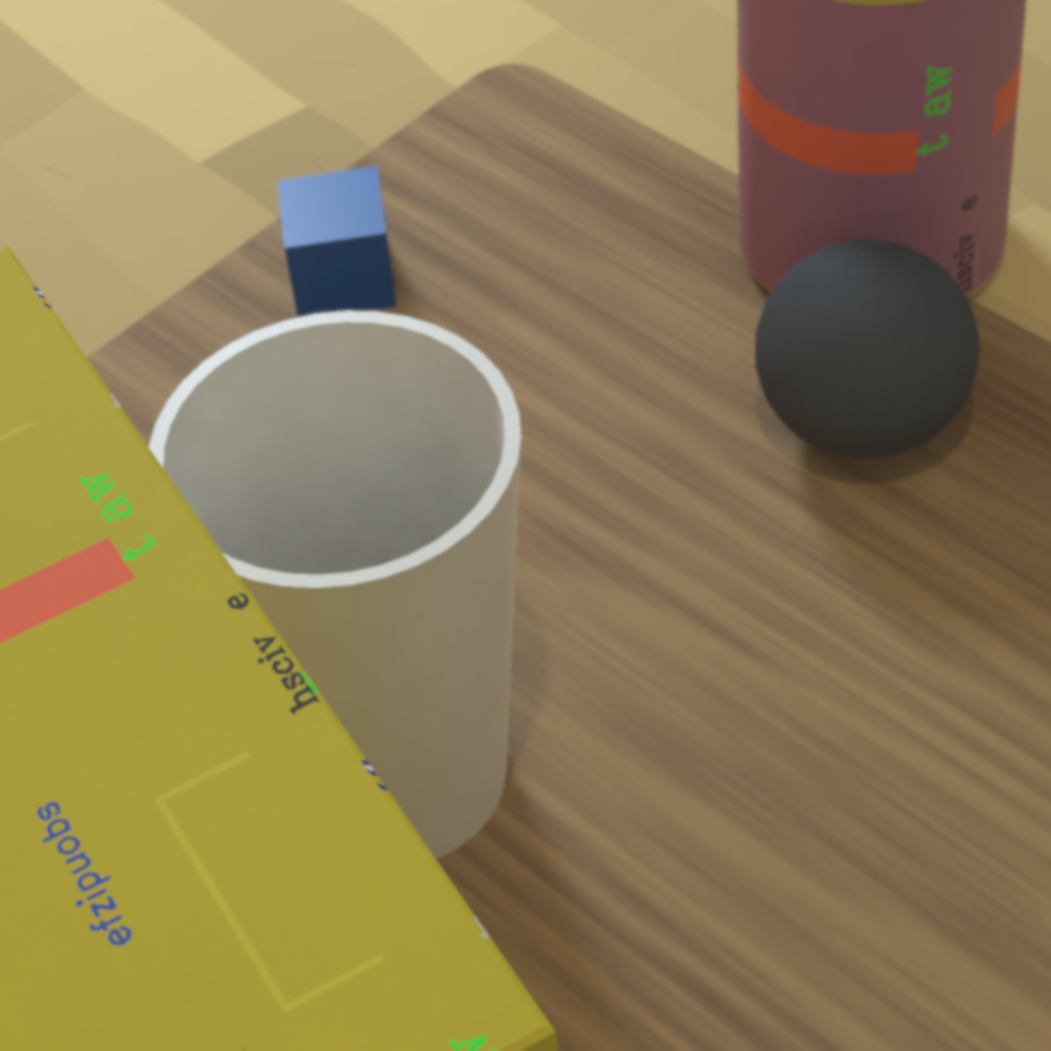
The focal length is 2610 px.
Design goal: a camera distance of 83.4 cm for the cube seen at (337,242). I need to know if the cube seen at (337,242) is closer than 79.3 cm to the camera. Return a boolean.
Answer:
True
